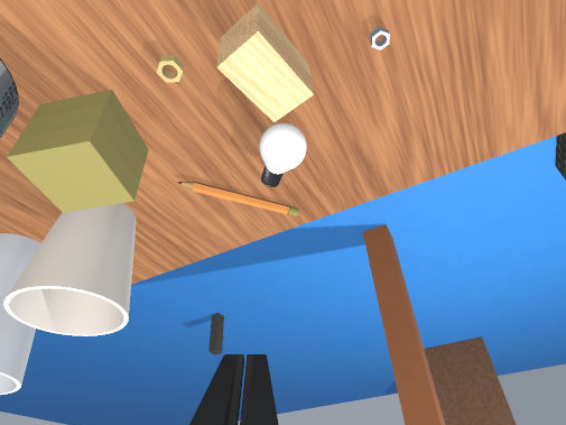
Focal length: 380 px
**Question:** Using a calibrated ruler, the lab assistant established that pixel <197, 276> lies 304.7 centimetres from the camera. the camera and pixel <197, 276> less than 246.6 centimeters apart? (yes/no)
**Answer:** No

